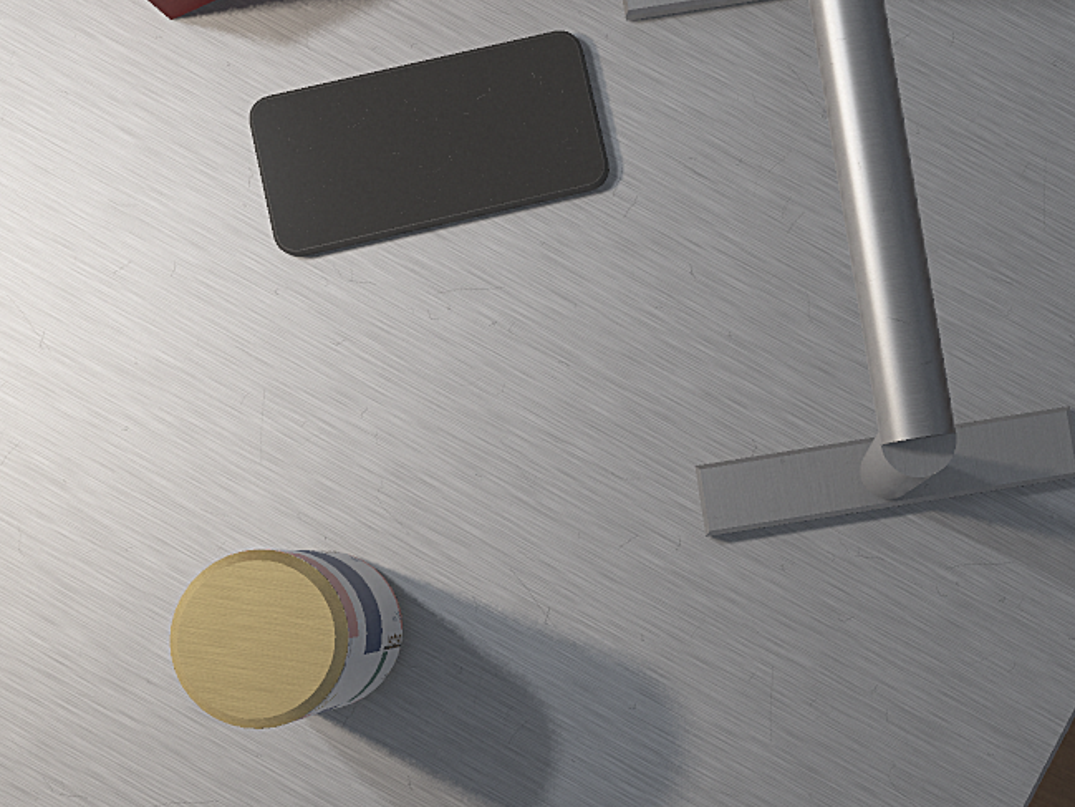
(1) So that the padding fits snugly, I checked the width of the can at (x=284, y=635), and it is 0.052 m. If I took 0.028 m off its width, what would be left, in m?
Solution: 0.024 m
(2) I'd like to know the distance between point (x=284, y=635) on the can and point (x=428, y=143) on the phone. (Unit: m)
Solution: ~0.195 m
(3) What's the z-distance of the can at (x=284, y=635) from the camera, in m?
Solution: ~0.684 m
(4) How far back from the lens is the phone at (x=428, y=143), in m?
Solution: ~0.793 m
